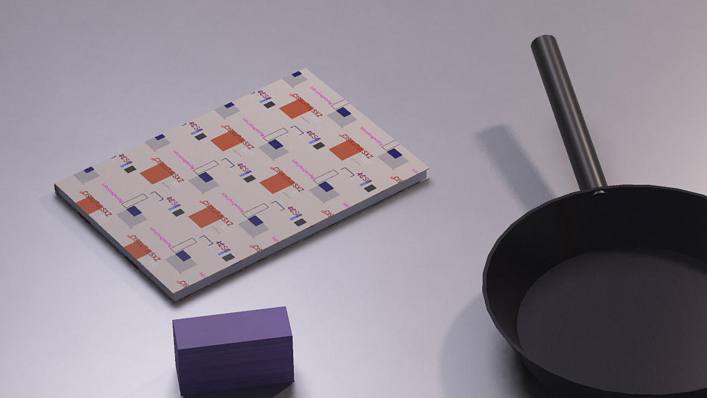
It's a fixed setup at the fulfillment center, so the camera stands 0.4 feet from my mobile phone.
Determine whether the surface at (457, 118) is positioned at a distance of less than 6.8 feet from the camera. No
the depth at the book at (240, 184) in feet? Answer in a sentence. The depth at the book at (240, 184) is 7.9 feet.
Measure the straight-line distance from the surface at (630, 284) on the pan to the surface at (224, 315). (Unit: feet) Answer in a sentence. Between the surface at (630, 284) on the pan and the surface at (224, 315), the distance is 1.1 feet.
